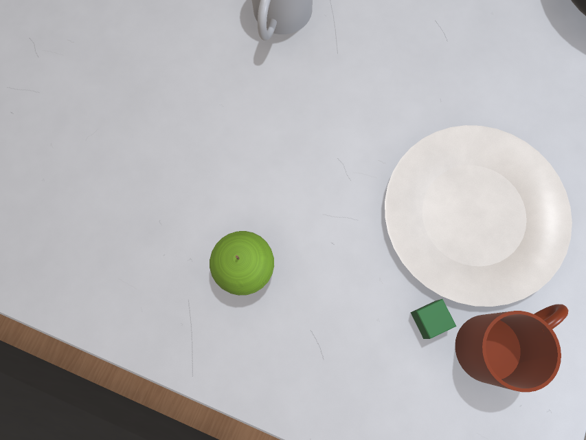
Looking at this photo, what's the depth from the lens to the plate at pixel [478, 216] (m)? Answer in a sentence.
That's 0.516 m.
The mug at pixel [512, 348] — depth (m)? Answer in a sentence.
The camera is 0.483 m from the mug at pixel [512, 348].
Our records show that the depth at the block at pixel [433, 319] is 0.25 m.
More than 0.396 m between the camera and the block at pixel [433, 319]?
No.
